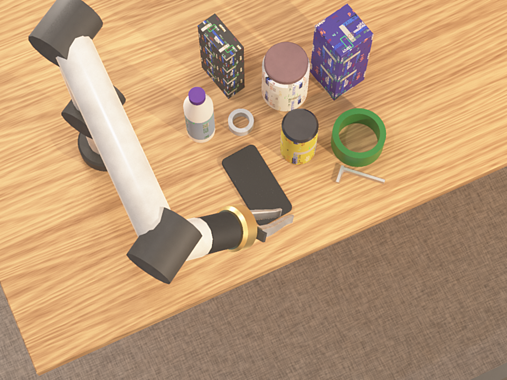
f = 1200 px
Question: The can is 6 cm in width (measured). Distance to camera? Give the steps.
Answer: Actual size = 6.0 cm (from the question)
Endpoints: (281, 134), (317, 138)
Size in the image = sqrt((317 - 281)^2 + (138 - 134)^2) = 36 px
Distance = focal length * actual size / size in the image = 1200 * 6.0 / 36 = 200.0 cm
